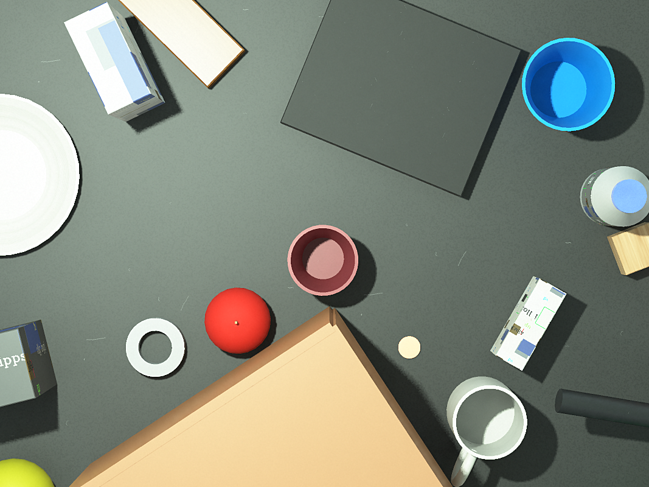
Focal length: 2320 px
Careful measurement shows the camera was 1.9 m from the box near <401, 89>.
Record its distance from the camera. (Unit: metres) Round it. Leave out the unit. 1.9
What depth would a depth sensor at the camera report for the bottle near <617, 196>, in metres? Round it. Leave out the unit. 1.8
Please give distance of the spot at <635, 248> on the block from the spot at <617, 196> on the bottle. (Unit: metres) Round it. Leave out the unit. 0.1
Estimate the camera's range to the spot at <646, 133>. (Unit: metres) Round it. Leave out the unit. 1.9
